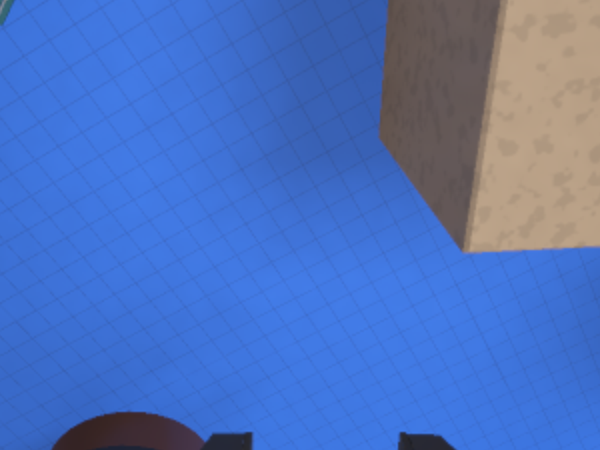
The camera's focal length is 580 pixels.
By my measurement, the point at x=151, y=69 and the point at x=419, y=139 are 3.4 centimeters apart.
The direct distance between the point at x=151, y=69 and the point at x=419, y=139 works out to 3.4 centimeters.
